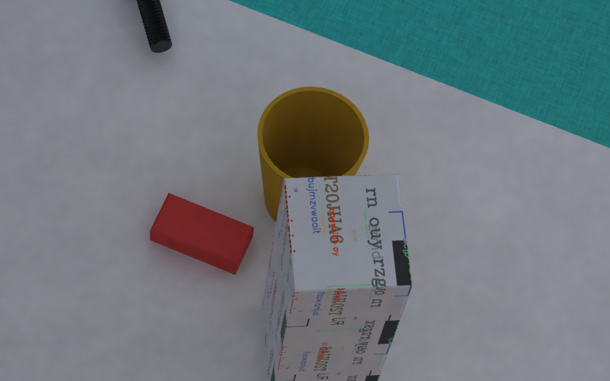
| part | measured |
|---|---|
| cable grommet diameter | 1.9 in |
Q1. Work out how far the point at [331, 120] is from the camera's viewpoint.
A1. 46.9 in.

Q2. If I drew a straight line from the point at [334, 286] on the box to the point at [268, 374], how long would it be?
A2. 7.3 in.

